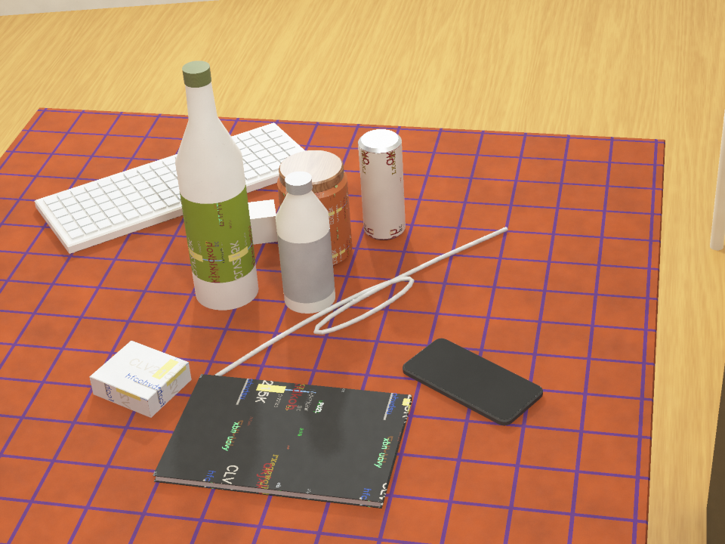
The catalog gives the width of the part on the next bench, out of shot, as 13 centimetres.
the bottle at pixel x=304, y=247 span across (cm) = 6
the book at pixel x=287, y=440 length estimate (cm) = 24
